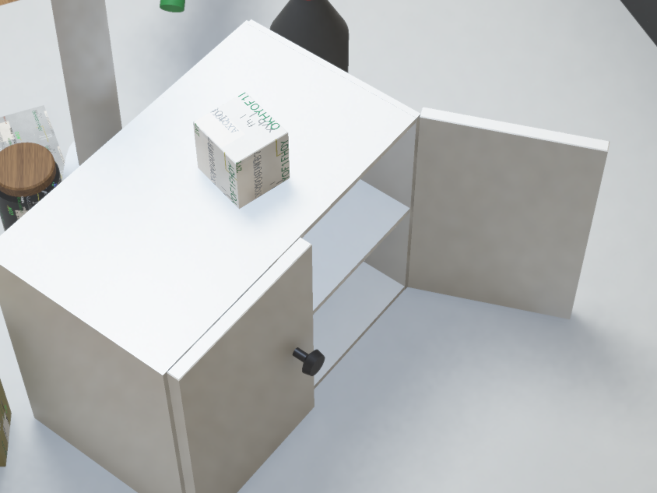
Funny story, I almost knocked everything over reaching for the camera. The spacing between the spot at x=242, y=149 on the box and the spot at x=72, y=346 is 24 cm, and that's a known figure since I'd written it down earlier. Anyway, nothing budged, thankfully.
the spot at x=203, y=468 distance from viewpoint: 142 cm.
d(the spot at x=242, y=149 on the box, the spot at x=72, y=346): 24 cm.
